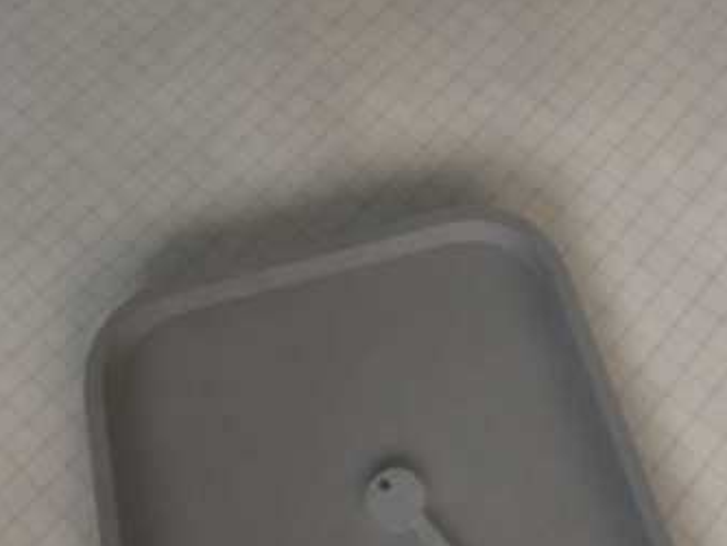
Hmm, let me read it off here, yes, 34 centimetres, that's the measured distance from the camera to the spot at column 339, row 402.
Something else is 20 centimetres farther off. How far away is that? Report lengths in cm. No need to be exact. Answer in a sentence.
Going by the figure you gave, it's 54 centimetres.
